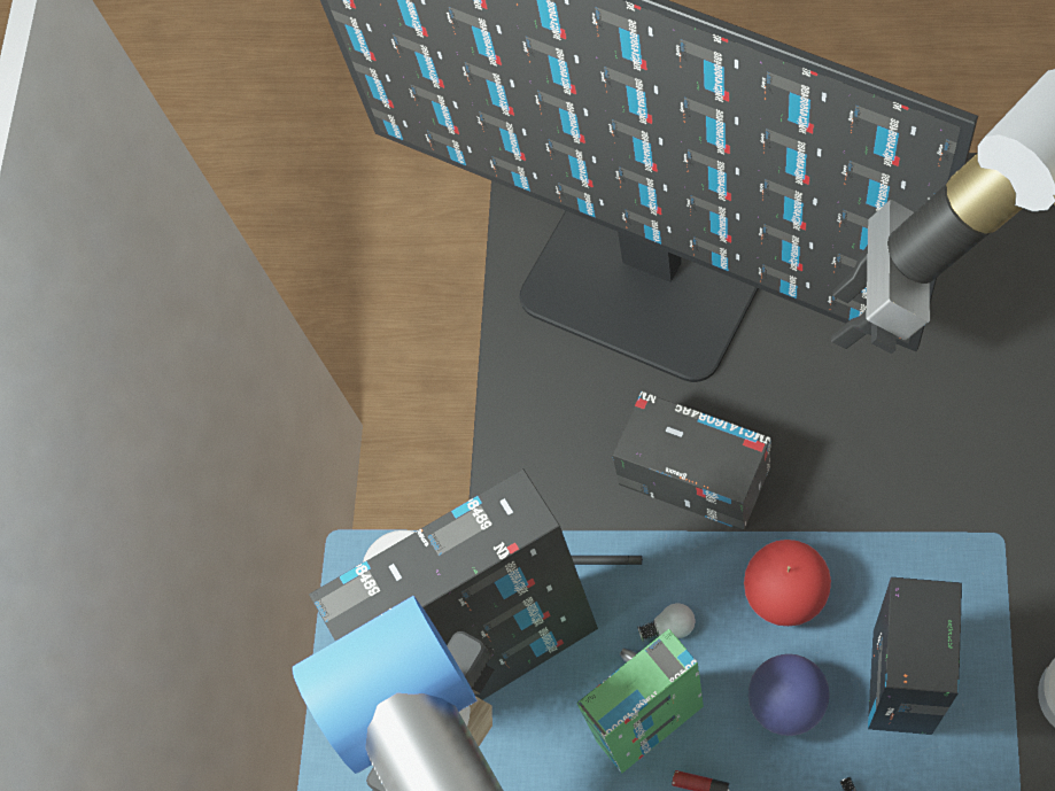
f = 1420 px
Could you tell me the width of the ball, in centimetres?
7.1
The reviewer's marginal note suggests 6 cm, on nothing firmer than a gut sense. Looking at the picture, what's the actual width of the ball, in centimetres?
7.1
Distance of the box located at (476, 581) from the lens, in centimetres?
105.5
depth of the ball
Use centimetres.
123.7
